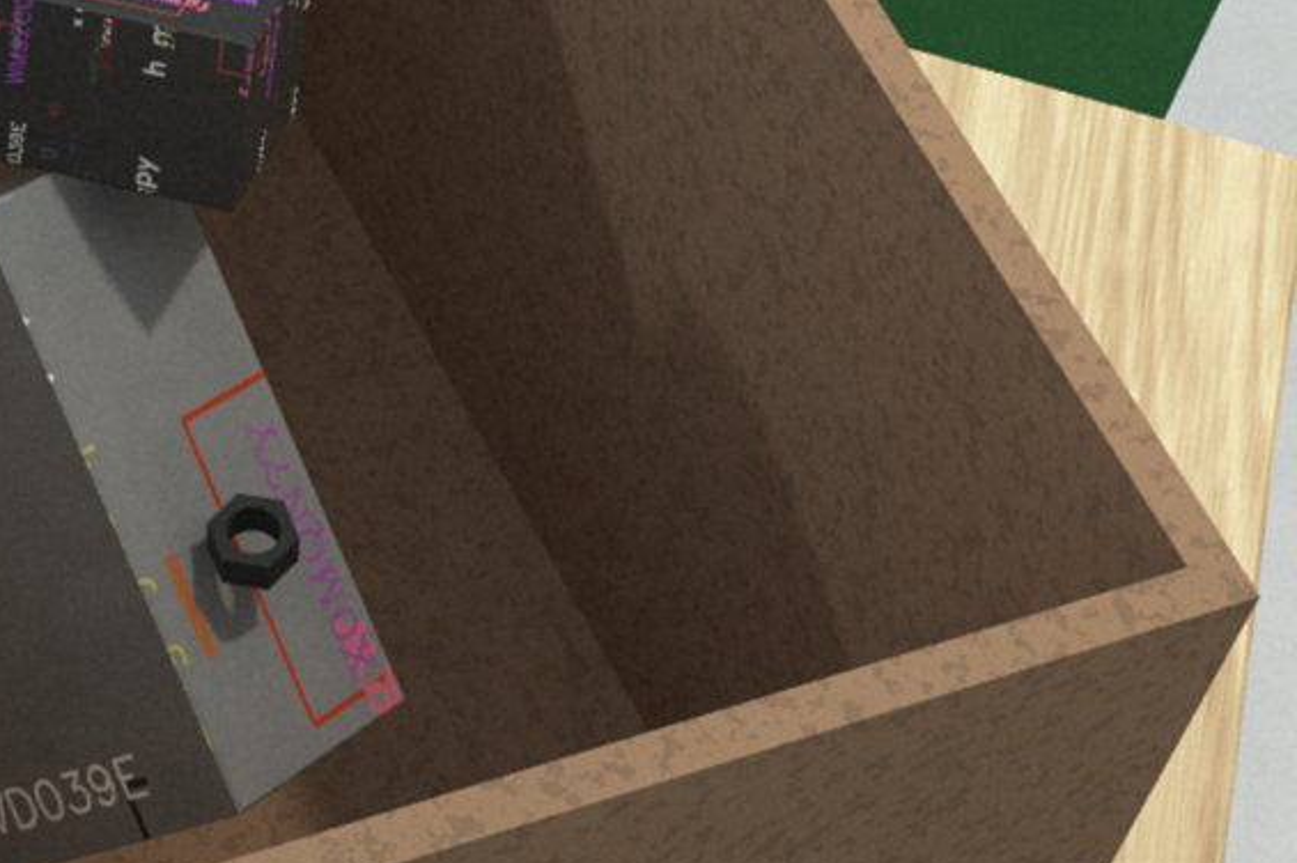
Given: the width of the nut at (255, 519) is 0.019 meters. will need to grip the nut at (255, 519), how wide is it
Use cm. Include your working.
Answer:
Real size = 1.9 cm, as given
There's nothing to calculate: the width is 1.9 cm.
